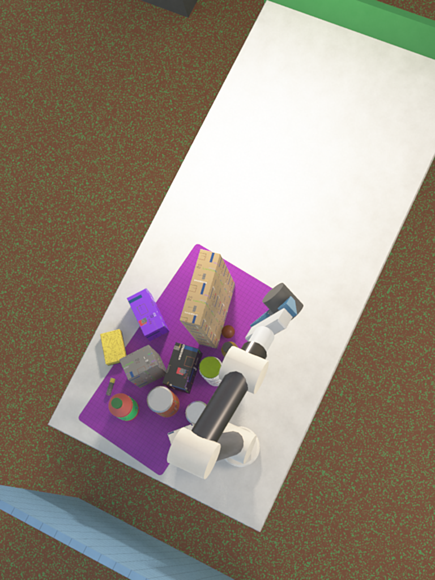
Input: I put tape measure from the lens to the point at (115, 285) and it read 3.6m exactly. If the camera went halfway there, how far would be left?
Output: 1.8m
